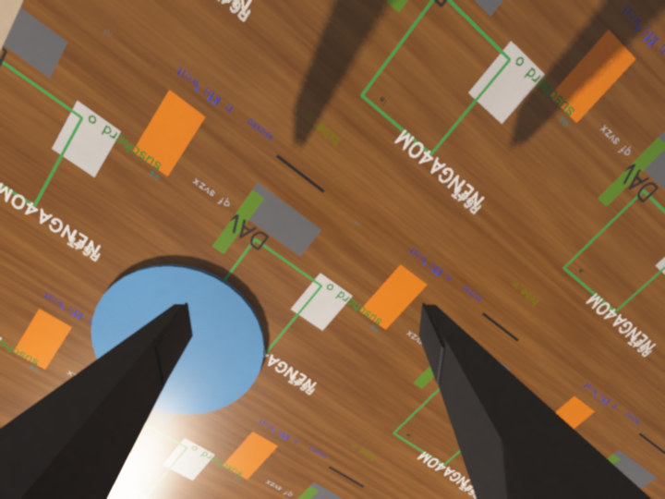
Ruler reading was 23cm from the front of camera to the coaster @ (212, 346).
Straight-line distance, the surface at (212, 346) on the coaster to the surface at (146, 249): 6.9cm.
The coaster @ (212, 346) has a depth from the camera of 23cm.
